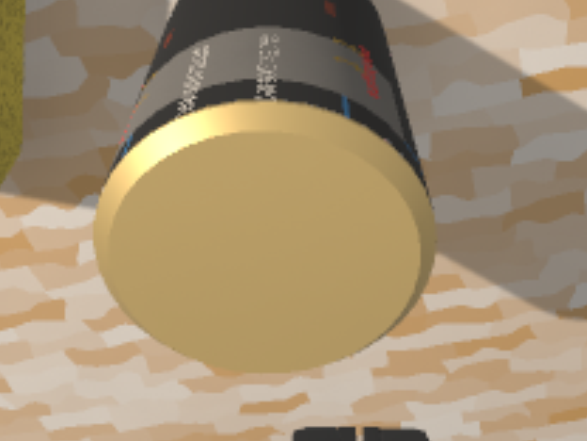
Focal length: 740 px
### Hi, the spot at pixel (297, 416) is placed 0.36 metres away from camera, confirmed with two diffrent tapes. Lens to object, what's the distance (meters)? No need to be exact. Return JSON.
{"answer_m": 0.36}

